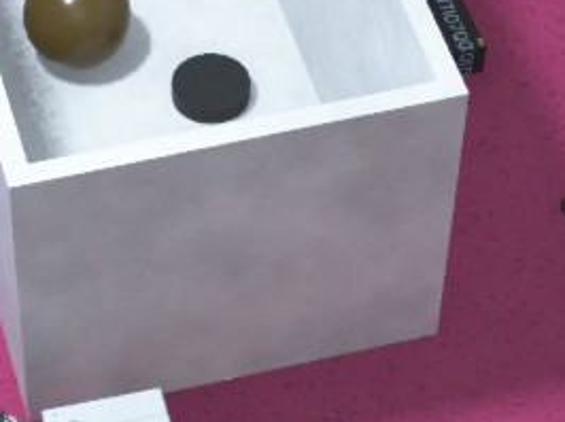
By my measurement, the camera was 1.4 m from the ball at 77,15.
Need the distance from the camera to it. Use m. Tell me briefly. From what you told me, 1.4 m.
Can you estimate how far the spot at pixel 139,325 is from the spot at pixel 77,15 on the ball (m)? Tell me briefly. It comes to 0.23 m.
